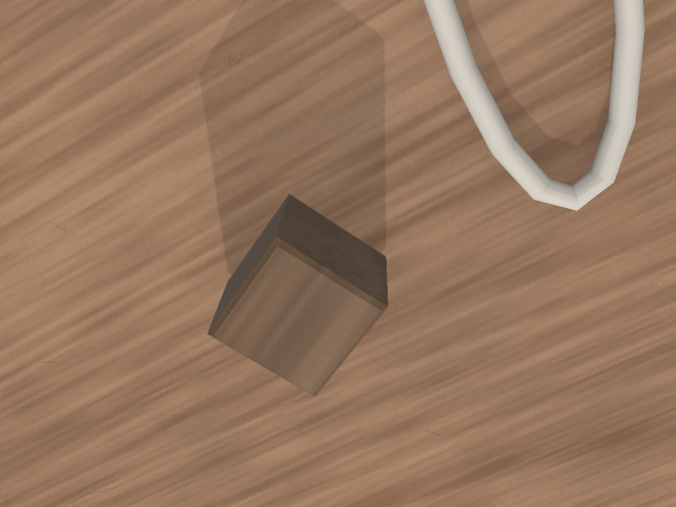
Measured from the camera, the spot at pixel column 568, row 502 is 0.213 m away.
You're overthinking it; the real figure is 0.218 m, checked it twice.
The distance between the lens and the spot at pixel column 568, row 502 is 0.218 m.
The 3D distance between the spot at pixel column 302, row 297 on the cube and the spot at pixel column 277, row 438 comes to 0.067 m.
